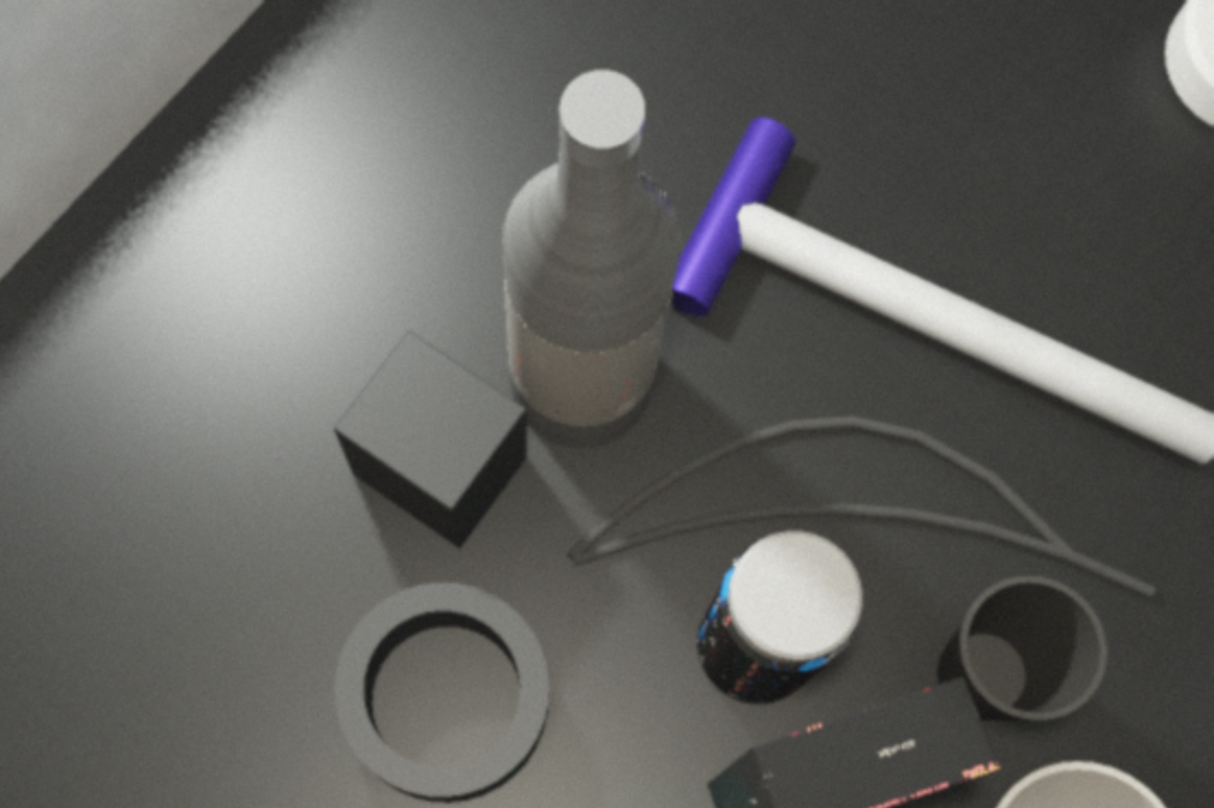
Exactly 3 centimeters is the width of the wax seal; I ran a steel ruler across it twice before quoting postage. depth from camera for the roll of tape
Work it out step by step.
Real size ≈ 10.2 cm
Edges: (335, 693), (546, 693)
Size in pixels = 546 - 335 = 211 px
Focal length ≈ 1630 px
Distance from the camera = focal length · real size / size in pixels = 1630 · 10.2 / 211 = 78.8 cm
